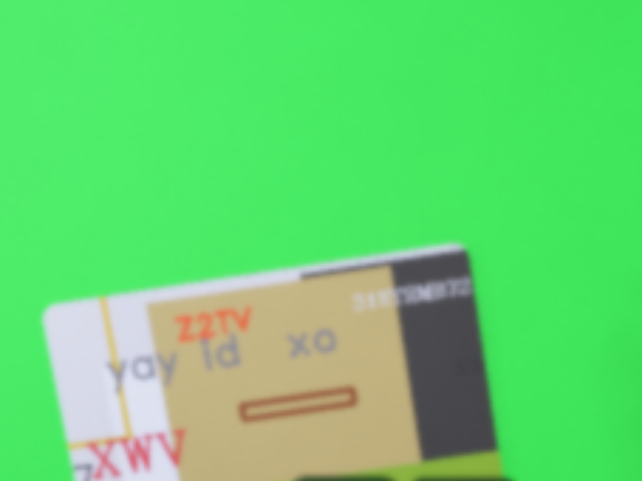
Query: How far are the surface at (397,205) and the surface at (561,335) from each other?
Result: ~42 millimeters.
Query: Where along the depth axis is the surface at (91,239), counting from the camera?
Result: ~250 millimeters.
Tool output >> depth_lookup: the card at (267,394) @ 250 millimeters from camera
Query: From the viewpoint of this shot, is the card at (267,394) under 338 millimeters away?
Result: Yes.
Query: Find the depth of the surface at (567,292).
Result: ~243 millimeters.
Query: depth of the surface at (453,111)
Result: ~240 millimeters.
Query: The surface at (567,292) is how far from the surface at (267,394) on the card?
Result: ~63 millimeters.
